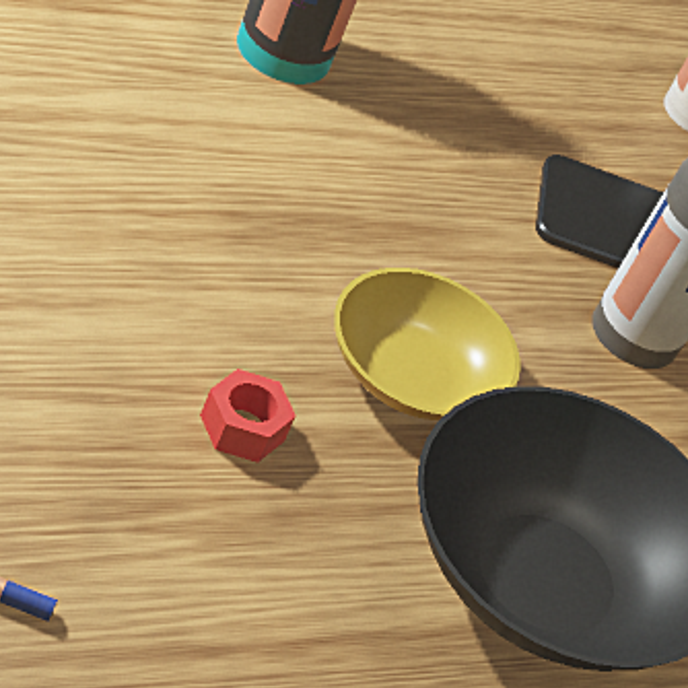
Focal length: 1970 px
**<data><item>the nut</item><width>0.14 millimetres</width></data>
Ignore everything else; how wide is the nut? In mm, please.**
That 0.14 millimetres doesn't fit this picture. I'd estimate 42 millimetres.

